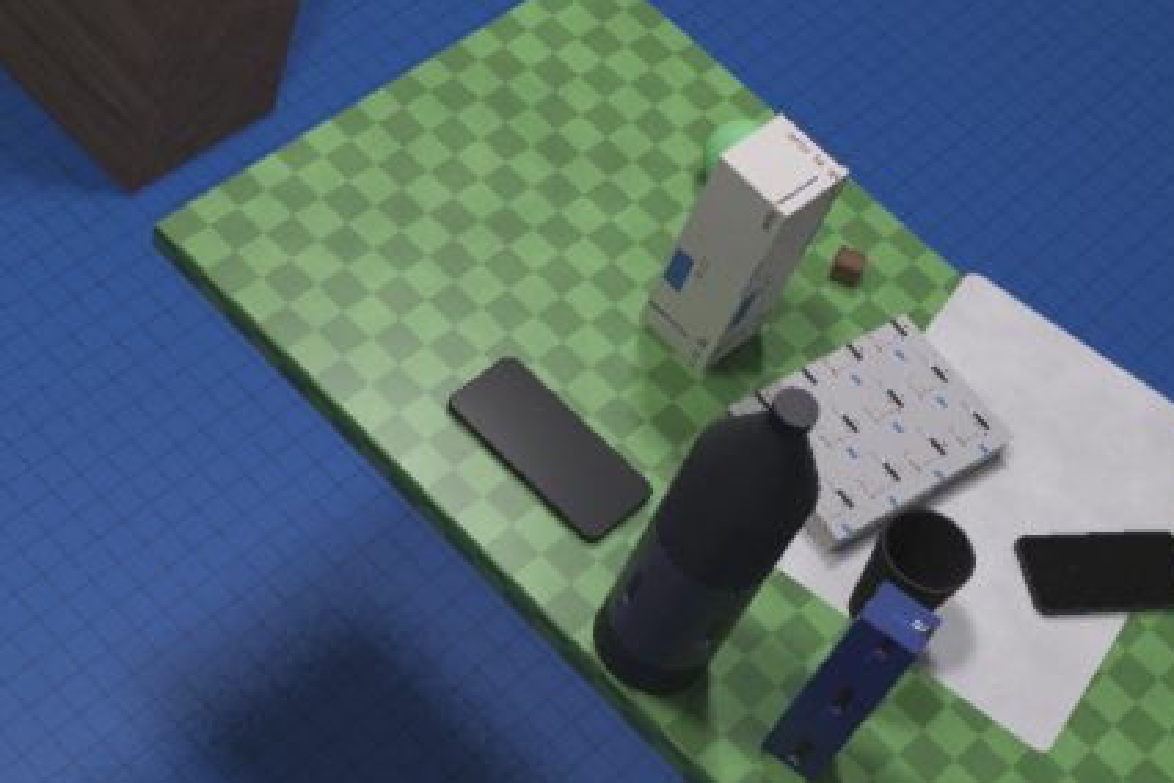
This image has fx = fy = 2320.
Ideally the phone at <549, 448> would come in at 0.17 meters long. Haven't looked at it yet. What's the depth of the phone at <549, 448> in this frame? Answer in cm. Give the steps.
Physical size ~ 15.7 cm
Opposite edges: (477, 378), (624, 519)
Size in the image = sqrt((624 - 477)**2 + (519 - 378)**2) = 204 px
Depth = focal length * physical size / size in the image = 2320 * 15.7 / 204 = 178.5 cm
